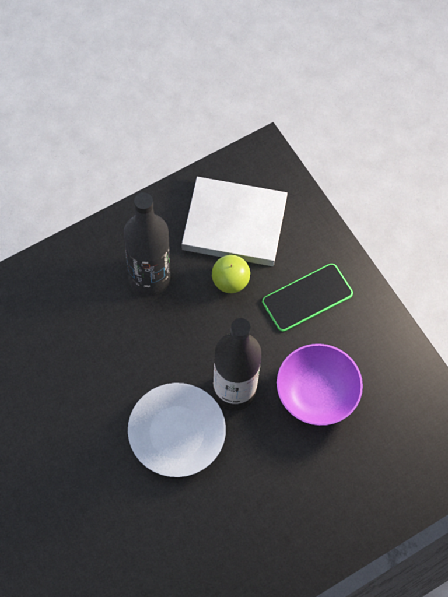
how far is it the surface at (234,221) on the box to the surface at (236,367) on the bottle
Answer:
I'd say 39 centimeters.
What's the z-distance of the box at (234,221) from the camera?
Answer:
About 223 centimeters.
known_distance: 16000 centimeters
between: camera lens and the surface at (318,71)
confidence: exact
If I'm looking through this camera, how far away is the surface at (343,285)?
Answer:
Close to 220 centimeters.
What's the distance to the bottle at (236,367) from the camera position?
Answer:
Close to 193 centimeters.
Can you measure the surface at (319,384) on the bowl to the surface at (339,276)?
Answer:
It's about 21 centimeters.
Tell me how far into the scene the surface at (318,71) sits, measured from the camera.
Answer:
About 334 centimeters, going by the photo. Is 16000 centimeters a typo?
